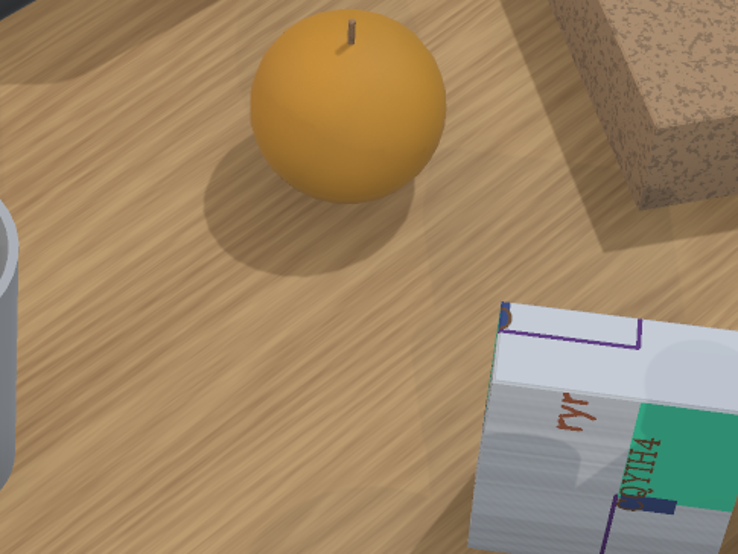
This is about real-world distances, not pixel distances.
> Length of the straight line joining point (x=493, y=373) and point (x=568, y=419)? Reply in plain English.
roughly 1 in
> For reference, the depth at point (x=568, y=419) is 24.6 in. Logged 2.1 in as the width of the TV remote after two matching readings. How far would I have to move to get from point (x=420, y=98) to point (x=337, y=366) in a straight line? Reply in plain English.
It comes to 3.8 in.
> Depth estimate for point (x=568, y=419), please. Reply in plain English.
The answer is 24.6 in.
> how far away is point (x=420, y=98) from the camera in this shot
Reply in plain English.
29 in from the camera.
